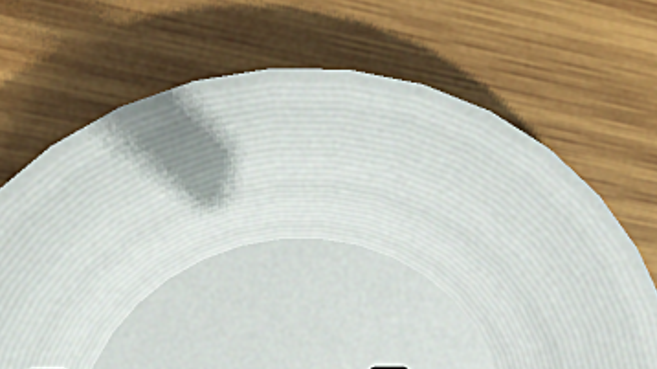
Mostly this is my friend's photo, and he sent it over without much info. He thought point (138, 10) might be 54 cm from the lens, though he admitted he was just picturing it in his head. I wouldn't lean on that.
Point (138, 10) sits 20 cm from the camera.
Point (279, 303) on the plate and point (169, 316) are 3.1 cm apart.
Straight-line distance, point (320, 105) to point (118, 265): 6.9 cm.
